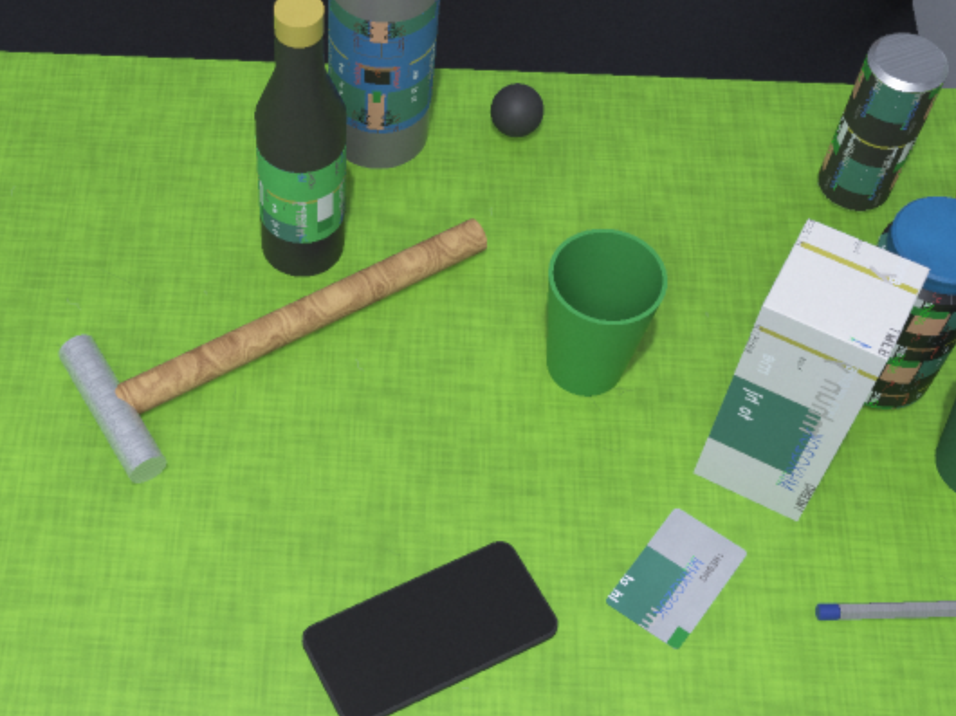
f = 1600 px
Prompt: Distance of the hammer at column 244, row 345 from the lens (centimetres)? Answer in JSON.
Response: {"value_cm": 108.3}

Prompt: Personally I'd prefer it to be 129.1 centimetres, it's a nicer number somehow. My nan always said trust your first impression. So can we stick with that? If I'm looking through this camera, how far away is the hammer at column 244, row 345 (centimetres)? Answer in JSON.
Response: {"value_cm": 108.3}

